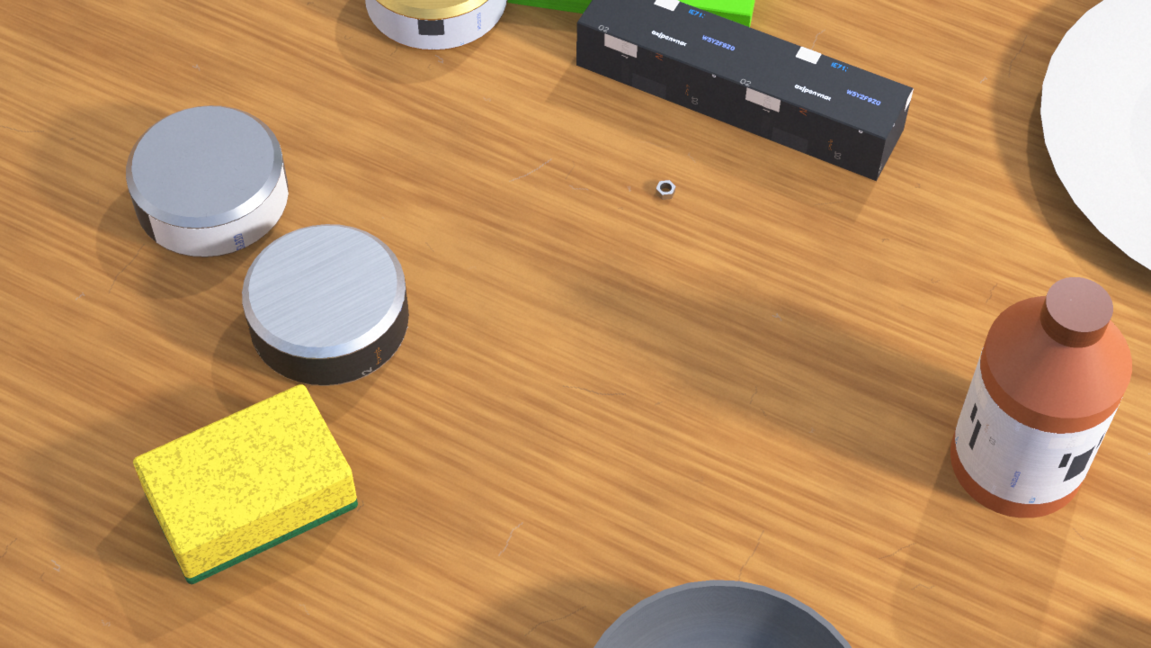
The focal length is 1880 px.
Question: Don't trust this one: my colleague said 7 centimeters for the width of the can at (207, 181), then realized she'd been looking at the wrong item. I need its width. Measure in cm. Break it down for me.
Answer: Distance from the camera ≈ 101.8 cm
Edges: (130, 196), (285, 165)
Span in pixels = √((285 - 130)² + (196 - 165)²) = 158 px
True span = distance from the camera × span in pixels / focal length = 101.8 × 158 / 1880 = 8.6 cm
